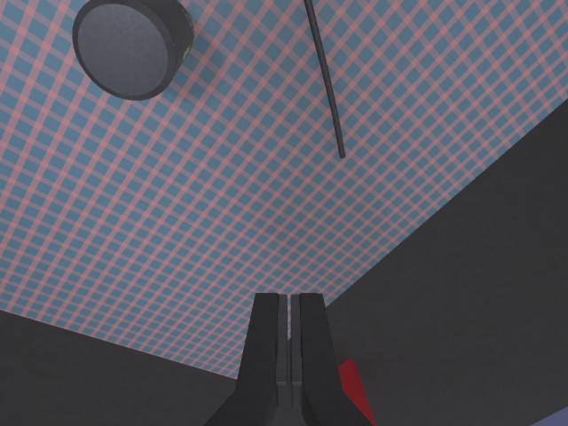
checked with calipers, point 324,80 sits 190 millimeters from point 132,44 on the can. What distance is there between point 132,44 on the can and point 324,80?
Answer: I get 190 millimeters.
